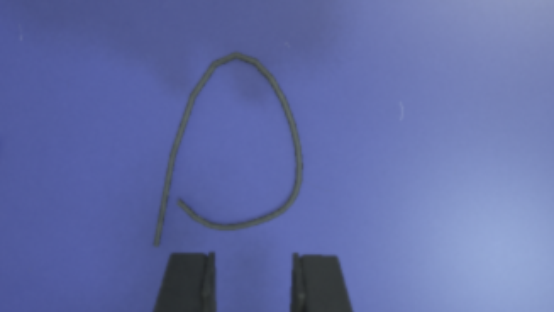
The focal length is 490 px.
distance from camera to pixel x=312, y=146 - 0.229 m.
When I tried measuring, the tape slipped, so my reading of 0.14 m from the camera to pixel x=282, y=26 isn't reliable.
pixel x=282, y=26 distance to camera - 0.221 m.
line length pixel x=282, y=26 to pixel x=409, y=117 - 0.069 m.
